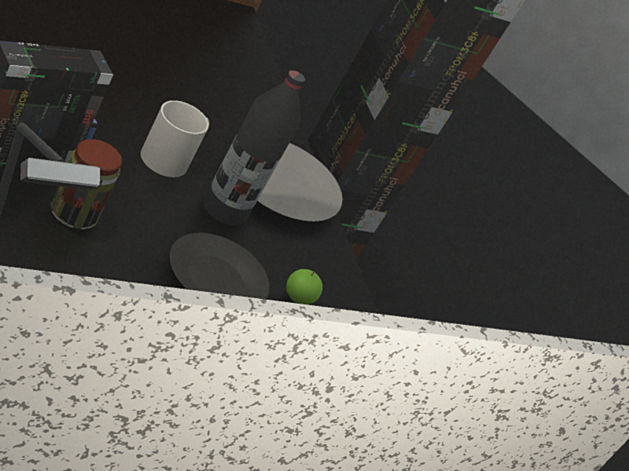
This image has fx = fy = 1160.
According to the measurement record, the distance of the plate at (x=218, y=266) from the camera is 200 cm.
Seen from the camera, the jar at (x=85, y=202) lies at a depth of 187.1 cm.
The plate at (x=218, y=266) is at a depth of 200 cm.
